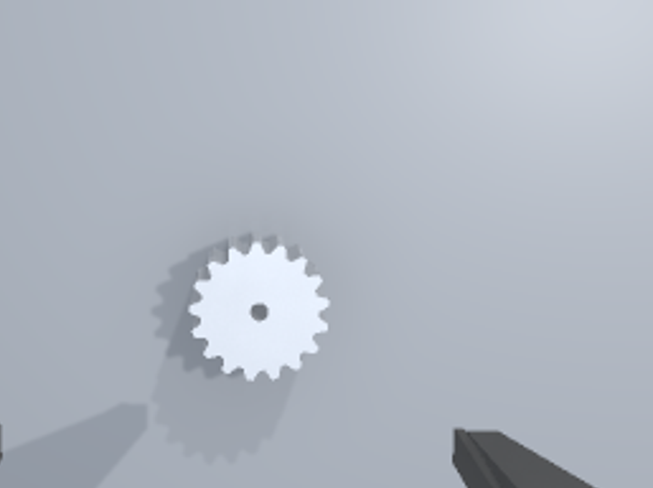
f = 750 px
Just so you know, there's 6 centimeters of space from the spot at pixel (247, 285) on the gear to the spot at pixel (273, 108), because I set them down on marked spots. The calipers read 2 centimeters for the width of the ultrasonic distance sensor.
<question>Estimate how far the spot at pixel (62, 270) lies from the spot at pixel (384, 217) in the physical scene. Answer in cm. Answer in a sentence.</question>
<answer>A string stretched from the spot at pixel (384, 217) to the spot at pixel (62, 270) would measure 11 centimeters.</answer>
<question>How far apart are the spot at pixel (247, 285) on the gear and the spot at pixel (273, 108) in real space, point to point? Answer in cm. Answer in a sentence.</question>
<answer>The segment joining the spot at pixel (247, 285) on the gear and the spot at pixel (273, 108) has a length of 6 centimeters.</answer>
